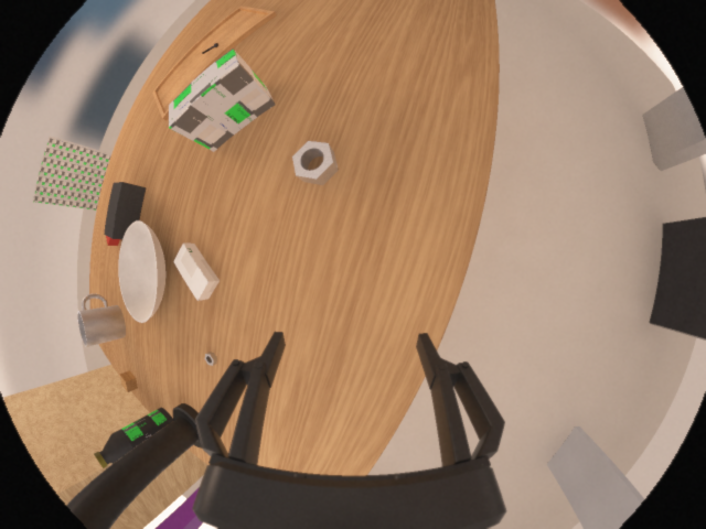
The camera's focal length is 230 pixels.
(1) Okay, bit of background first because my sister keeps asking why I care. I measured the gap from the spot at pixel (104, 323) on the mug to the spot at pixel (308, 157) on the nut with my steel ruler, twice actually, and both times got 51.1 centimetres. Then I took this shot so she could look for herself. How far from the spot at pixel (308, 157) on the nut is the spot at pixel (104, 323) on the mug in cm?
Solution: 51.1
